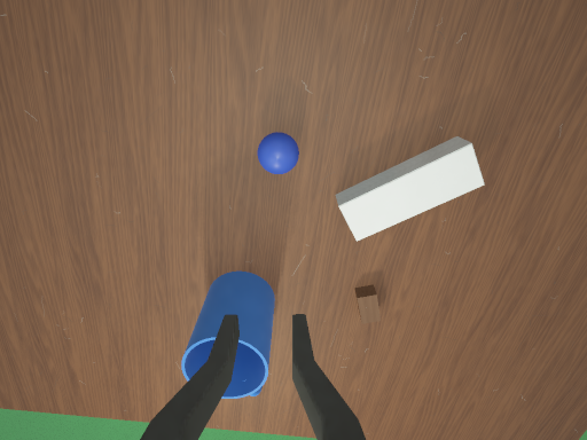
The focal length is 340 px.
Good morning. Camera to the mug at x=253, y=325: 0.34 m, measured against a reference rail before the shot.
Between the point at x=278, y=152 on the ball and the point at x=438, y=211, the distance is 0.195 m.
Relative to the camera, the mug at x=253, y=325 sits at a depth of 0.34 m.
